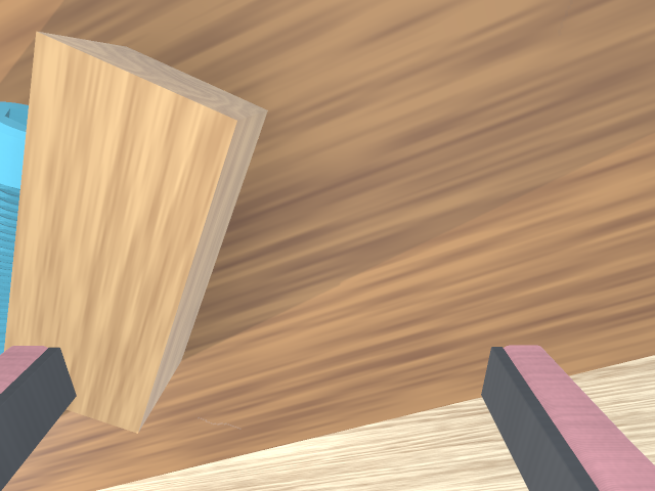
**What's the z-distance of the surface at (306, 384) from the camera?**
152 mm

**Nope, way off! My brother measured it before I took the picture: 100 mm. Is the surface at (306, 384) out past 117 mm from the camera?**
No

